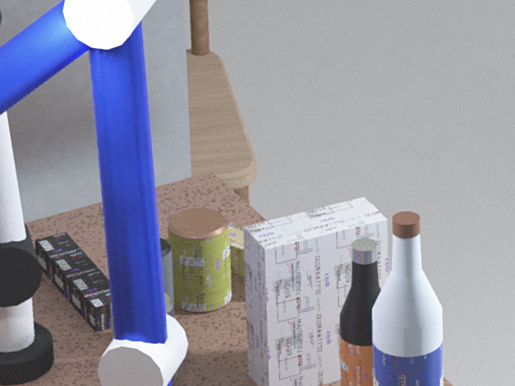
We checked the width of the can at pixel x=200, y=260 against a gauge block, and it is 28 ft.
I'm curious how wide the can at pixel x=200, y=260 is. 28 ft can't be right. It looks like about 0.2 ft.
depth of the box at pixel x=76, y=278 Looks like 16.1 ft.
